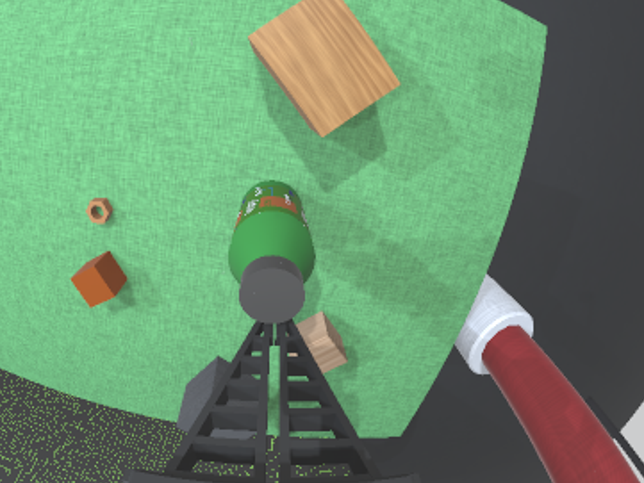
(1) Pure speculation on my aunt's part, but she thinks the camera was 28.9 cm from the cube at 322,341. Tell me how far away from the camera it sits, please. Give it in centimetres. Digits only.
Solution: 28
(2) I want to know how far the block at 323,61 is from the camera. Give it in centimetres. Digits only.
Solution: 17.3
